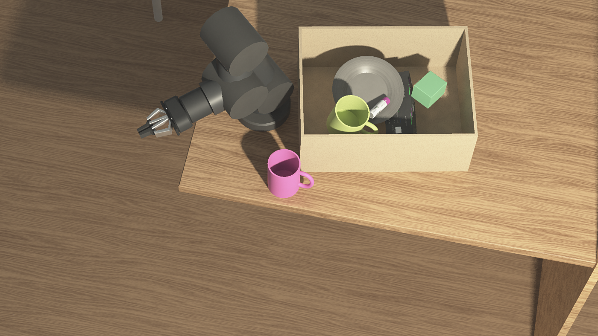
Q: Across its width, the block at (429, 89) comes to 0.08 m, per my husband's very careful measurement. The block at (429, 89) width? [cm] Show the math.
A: True size ≈ 8.0 cm (your figure)
No estimate is needed, so the answer is 8.0 cm.
